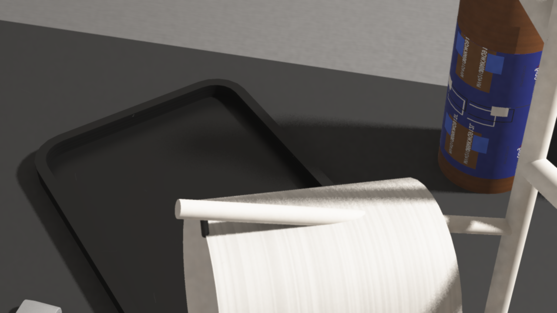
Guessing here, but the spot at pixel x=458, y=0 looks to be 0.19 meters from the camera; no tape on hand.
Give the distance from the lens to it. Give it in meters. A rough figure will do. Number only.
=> 2.48
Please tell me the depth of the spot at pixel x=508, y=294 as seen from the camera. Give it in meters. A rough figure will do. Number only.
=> 0.37
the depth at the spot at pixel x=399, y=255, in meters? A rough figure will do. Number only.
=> 0.31
